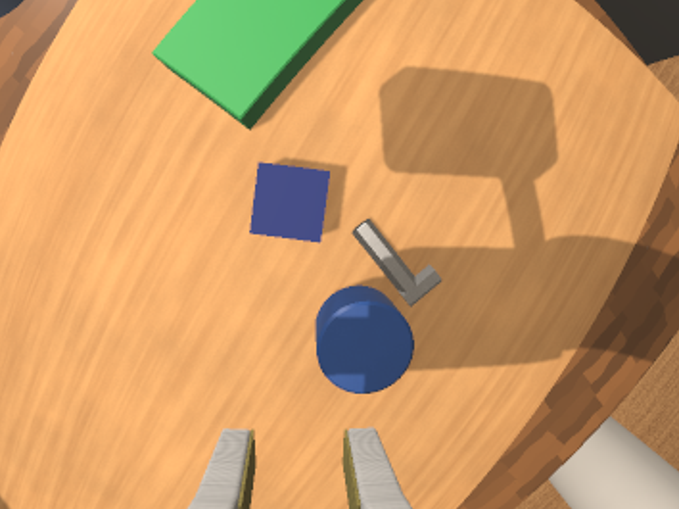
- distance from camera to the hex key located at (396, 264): 7.2 inches
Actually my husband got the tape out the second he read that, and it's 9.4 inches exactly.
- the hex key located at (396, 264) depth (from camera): 9.4 inches
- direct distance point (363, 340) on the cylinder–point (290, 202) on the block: 2.9 inches
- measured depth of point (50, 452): 9.8 inches
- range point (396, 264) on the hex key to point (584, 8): 8.6 inches
